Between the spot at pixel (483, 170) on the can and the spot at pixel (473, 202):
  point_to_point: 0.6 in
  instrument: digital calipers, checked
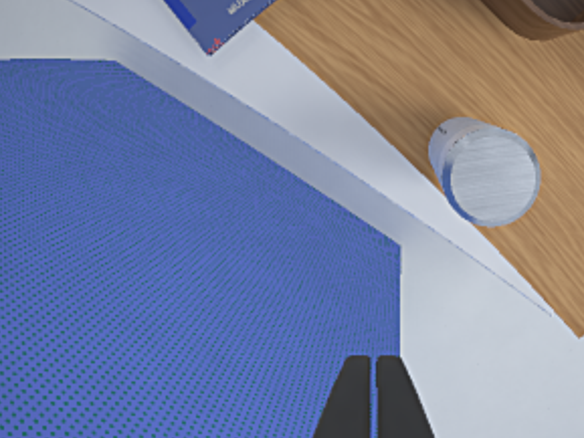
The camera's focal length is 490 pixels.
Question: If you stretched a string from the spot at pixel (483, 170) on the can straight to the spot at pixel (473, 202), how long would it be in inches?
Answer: 0.6

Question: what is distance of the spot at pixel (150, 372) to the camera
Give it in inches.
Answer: 14.7

